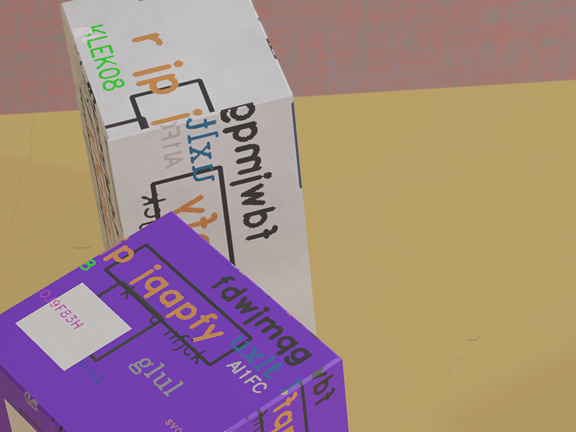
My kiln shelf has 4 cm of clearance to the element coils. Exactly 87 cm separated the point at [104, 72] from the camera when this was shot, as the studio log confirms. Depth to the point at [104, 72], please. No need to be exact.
87 cm.
